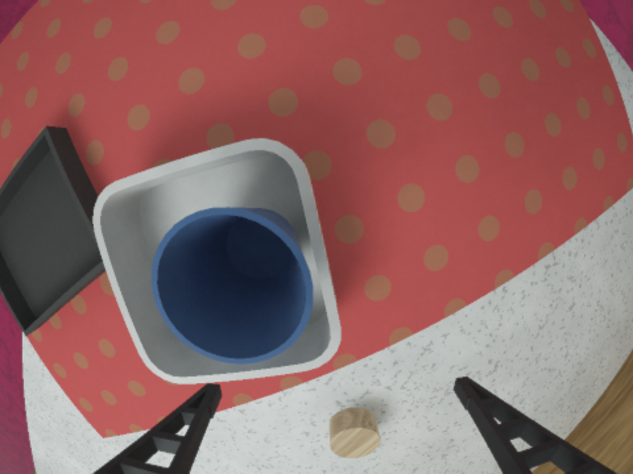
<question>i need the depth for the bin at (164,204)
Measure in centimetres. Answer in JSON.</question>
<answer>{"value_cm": 20.4}</answer>
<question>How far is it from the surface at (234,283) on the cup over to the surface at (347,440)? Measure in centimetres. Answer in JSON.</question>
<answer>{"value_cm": 16.1}</answer>
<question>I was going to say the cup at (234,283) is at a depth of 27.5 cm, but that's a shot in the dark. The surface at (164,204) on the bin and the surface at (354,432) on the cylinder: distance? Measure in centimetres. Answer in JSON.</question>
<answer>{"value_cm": 22.8}</answer>
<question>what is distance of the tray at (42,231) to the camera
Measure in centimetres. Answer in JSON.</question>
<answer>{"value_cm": 20.6}</answer>
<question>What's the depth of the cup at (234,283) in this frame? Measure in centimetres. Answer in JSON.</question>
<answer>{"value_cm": 19.4}</answer>
